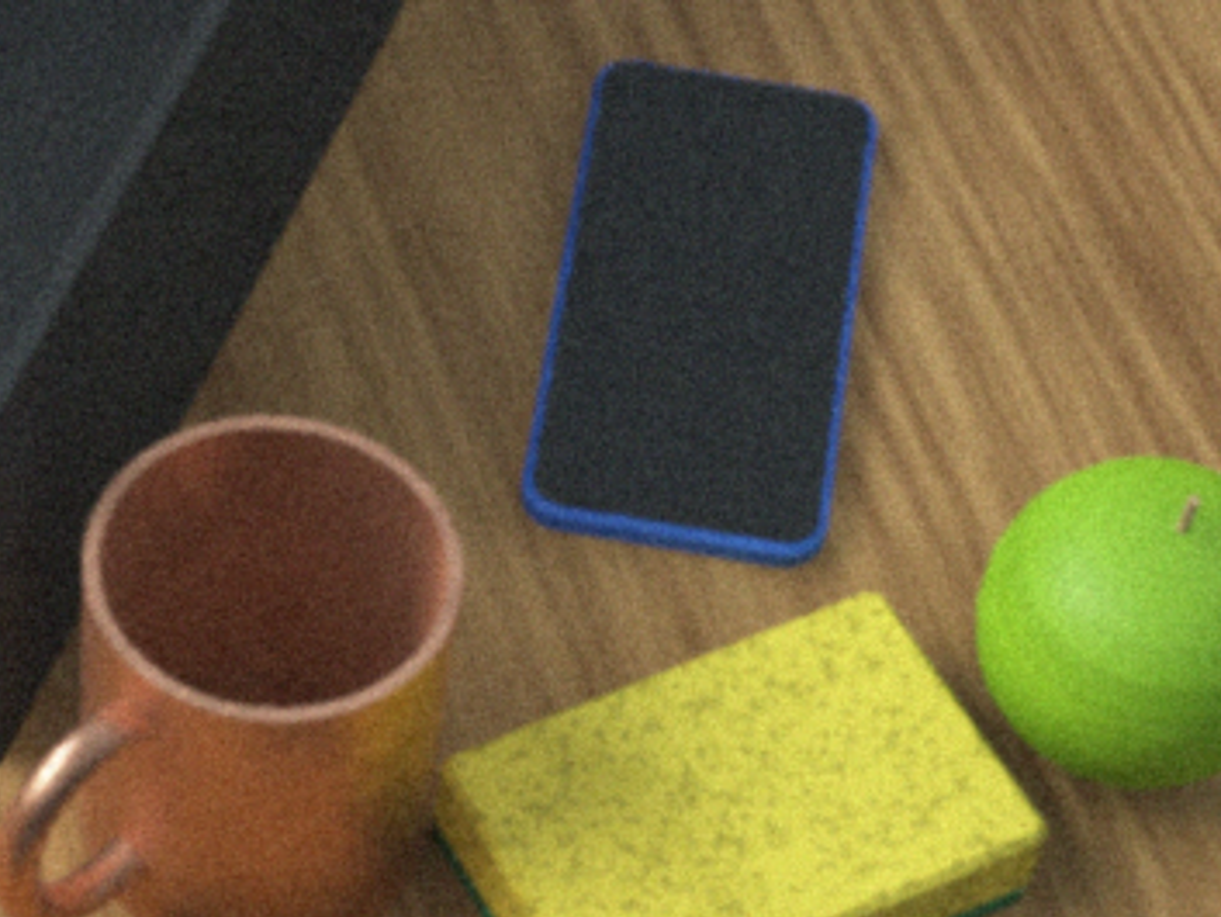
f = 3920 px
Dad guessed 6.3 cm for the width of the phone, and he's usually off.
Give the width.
I'd estimate 6.9 cm.
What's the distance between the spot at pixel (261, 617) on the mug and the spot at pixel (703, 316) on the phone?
I get 14.8 cm.
